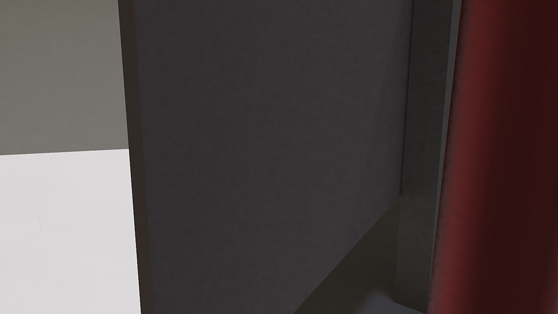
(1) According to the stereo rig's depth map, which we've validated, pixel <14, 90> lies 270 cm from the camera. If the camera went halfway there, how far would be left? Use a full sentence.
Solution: It works out to 135 cm.
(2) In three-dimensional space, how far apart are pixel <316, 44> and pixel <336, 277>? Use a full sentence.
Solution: The vector from pixel <316, 44> to pixel <336, 277> has a length of 29 cm.
